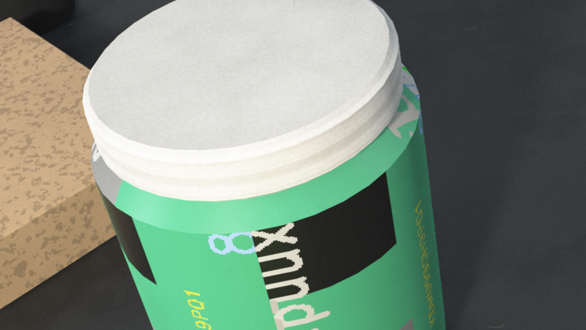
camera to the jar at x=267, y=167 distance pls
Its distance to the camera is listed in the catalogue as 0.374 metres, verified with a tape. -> 0.374 metres.
